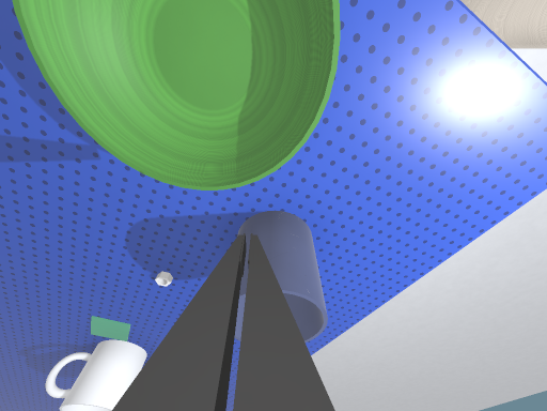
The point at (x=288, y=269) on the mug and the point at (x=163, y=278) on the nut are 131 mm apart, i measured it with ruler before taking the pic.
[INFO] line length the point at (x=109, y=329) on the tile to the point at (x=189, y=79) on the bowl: 281 mm
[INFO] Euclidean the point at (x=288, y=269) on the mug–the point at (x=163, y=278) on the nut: 131 mm
